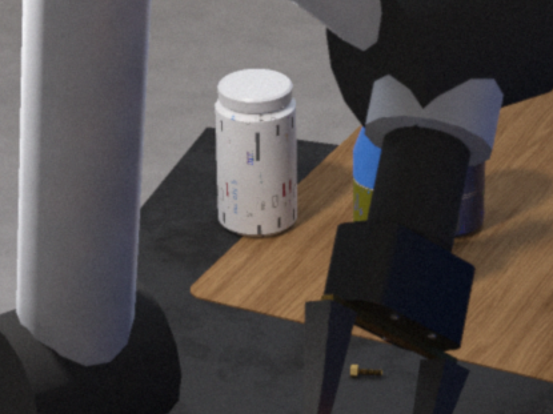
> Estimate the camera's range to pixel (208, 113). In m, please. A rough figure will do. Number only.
4
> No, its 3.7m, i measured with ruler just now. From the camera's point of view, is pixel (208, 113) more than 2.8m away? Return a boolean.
True
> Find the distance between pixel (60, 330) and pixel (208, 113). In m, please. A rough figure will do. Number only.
2.1
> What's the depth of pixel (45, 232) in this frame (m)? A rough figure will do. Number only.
1.6
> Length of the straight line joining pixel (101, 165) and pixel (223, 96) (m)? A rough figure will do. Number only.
0.6
